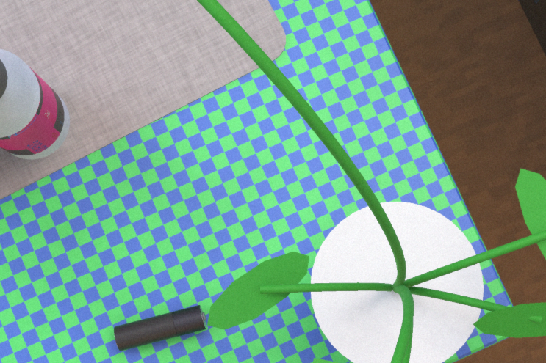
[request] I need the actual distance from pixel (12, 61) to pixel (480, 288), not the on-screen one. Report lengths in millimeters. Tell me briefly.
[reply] About 259mm, straight-line.
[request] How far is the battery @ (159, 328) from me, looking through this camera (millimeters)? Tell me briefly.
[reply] 590mm.
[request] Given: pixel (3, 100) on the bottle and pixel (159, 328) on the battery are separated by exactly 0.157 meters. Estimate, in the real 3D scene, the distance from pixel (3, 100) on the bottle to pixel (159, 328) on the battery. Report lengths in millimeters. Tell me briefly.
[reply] I'll go with the given 157mm.
